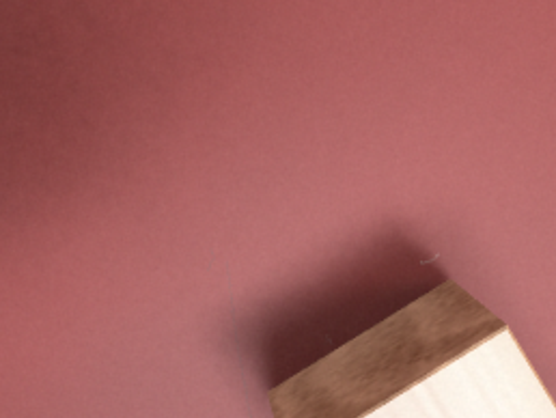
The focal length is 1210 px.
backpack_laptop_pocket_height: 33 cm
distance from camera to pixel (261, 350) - 24.8 cm
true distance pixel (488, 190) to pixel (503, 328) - 4.8 cm
